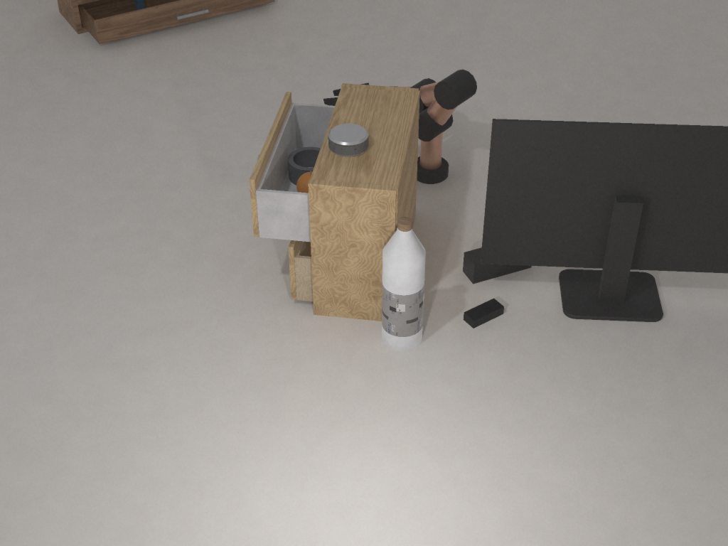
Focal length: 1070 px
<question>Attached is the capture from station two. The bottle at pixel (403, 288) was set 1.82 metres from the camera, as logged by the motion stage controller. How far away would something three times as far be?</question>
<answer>5.46 metres</answer>
